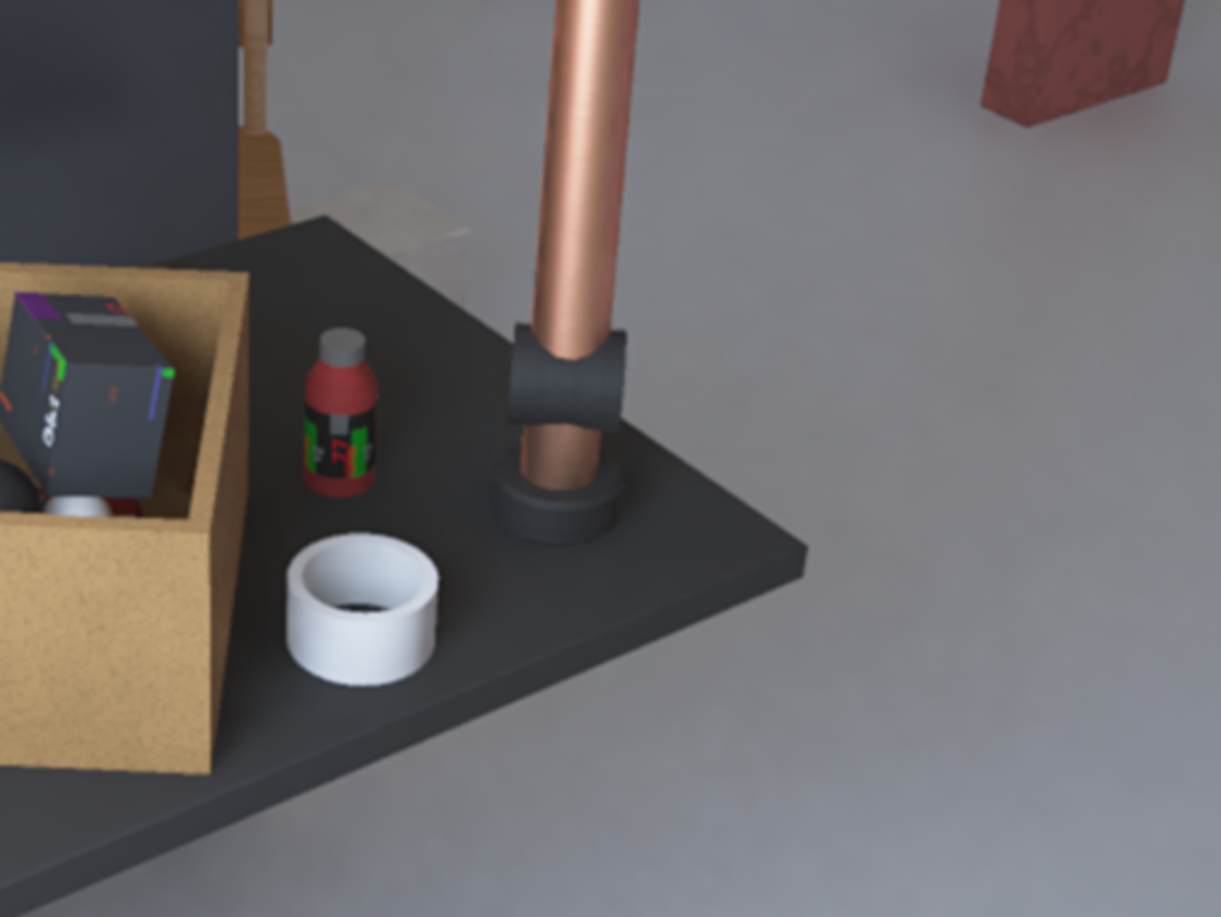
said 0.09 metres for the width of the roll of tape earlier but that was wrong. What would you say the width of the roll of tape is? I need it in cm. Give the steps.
Distance from the camera ~ 145.7 cm
Opposite edges: (288, 610), (435, 610)
Size in pixels = 435 - 288 = 147 px
Focal length ~ 2380 px
Real size = distance from the camera * size in pixels / focal length = 145.7 * 147 / 2380 = 9.0 cm
